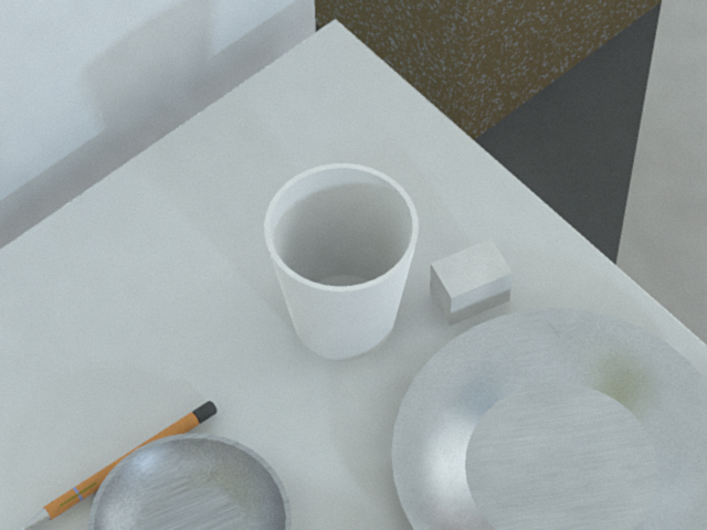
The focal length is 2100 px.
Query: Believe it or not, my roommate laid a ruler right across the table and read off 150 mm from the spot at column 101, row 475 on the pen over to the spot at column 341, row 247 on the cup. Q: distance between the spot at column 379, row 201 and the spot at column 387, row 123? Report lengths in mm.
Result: 105 mm
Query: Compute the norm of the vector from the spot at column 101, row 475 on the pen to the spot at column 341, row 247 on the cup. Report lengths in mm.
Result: Straight line: 150 mm.
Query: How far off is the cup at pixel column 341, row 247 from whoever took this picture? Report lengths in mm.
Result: Depth: 953 mm.
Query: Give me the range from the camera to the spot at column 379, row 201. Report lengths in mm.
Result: Depth: 922 mm.
